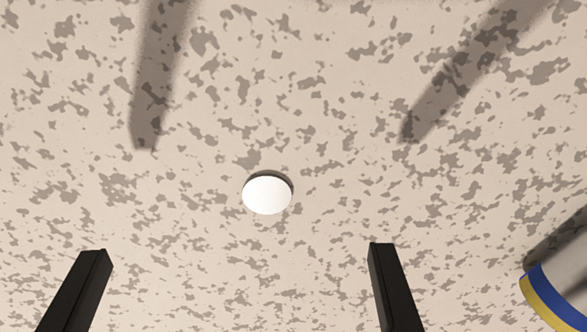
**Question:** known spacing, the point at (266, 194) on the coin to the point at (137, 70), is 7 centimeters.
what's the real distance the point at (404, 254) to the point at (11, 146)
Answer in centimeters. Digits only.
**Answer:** 17.7

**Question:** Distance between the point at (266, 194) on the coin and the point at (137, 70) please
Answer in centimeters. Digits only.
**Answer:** 7

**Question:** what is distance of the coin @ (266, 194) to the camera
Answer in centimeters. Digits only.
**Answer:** 17.5

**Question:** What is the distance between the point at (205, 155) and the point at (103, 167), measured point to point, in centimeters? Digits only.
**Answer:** 4.2

